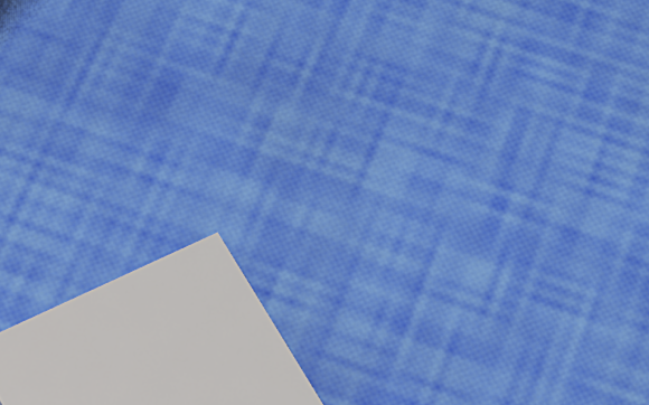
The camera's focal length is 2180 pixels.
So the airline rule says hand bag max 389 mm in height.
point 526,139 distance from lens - 466 mm
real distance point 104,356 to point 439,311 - 69 mm
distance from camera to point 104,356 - 428 mm
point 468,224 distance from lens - 455 mm
